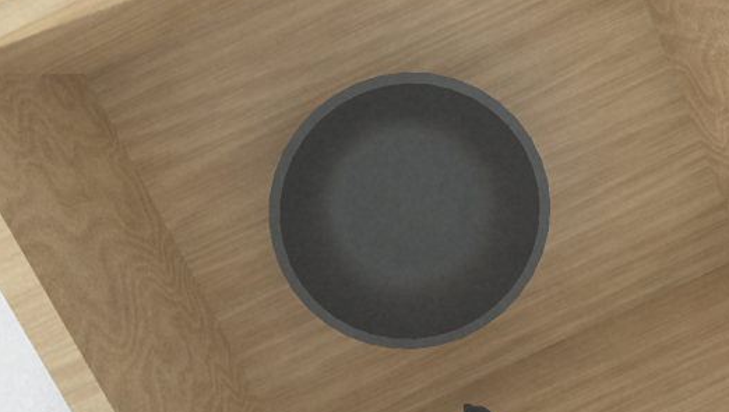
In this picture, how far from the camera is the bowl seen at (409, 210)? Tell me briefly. Estimated at 0.202 m.
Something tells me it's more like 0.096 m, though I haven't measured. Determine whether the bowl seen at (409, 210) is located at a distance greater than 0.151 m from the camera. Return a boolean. true
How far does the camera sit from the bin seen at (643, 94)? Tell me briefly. Roughly 0.201 m.
